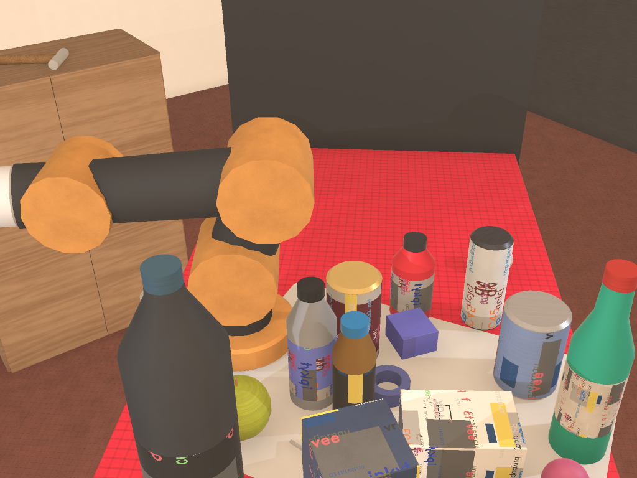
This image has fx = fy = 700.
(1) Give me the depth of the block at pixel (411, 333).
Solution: roughly 87.3 cm
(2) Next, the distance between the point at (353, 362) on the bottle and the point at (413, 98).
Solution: roughly 73 cm
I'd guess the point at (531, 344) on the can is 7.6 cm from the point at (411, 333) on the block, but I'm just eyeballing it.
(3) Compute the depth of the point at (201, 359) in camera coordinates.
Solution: roughly 52.8 cm
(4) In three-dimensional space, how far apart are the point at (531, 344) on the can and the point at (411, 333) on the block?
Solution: roughly 15.6 cm
